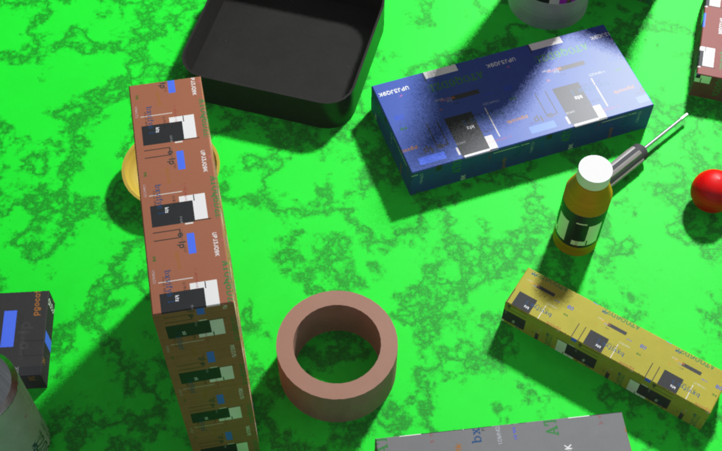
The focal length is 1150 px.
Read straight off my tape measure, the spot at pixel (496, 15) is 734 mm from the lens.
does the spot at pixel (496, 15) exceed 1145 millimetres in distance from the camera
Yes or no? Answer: No
